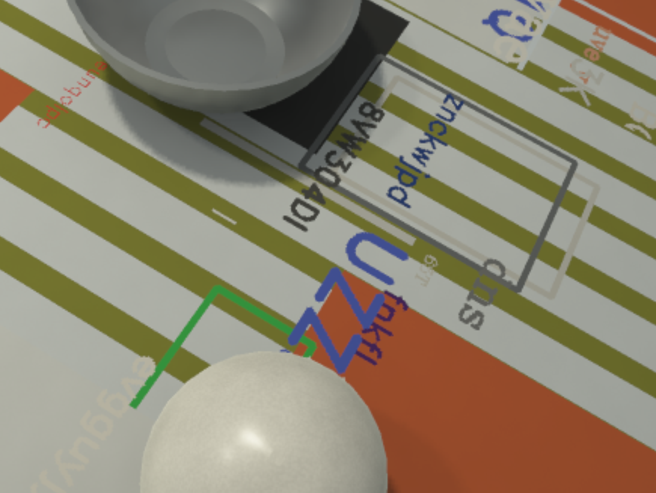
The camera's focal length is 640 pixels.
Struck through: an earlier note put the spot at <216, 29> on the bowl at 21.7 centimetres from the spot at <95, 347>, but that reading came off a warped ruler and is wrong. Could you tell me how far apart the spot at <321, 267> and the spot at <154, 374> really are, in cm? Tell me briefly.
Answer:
~8 centimetres
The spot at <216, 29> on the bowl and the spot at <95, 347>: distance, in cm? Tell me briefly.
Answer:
Close to 16.3 centimetres.
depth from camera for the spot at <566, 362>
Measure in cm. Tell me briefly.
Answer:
I'd estimate 26.9 centimetres.
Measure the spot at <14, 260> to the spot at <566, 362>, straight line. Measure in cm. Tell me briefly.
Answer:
Around 22.8 centimetres, point to point.
